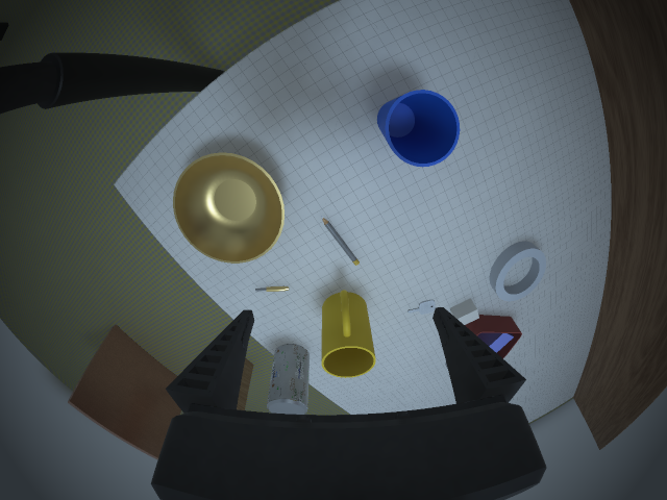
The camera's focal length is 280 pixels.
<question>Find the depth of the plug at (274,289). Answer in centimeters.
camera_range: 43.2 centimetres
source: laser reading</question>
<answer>43.2 centimeters.</answer>
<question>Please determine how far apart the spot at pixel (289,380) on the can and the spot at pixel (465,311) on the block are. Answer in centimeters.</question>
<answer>32.6 centimeters.</answer>
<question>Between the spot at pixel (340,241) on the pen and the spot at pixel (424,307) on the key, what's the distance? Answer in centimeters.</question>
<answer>20.3 centimeters.</answer>
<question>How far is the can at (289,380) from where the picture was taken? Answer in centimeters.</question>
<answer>43.2 centimeters.</answer>
